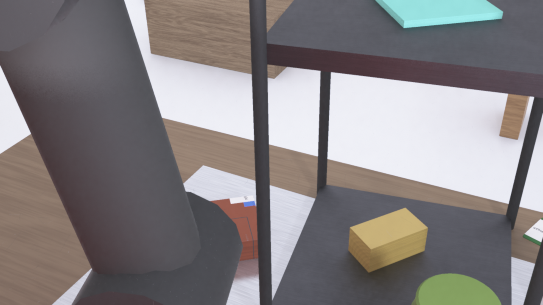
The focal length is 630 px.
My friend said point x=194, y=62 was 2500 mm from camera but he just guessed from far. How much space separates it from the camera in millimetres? ~2757 mm.
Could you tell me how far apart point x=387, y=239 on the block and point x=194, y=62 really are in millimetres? ~2172 mm.
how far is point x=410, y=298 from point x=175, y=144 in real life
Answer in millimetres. ~451 mm.
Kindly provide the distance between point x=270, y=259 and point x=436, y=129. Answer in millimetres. ~1761 mm.
